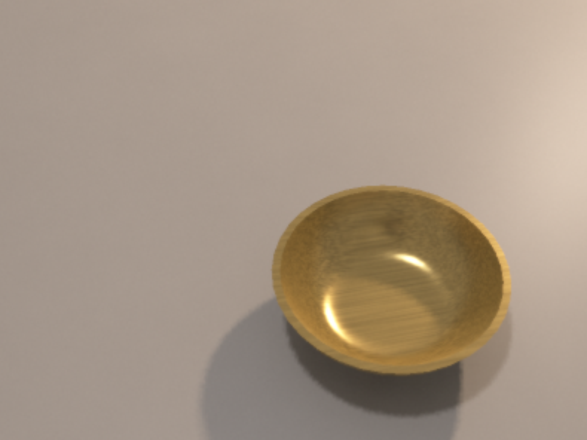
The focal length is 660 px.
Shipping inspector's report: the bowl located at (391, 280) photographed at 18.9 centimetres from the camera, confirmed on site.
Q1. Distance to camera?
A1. 18.9 centimetres

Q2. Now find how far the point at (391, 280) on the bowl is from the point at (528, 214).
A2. 5.7 centimetres

